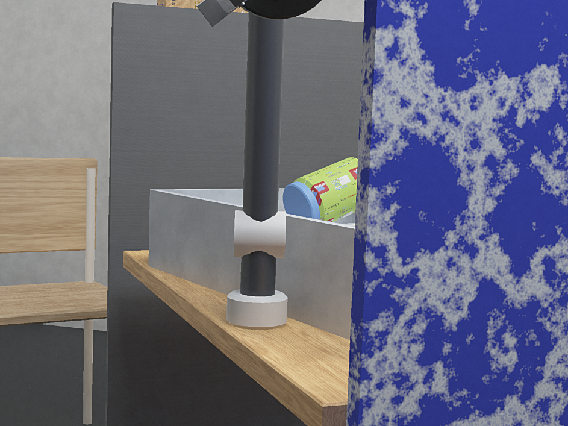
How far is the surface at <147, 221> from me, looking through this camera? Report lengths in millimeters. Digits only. 1625
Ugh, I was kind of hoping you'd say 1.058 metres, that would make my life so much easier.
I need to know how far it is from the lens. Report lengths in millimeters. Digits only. 1625
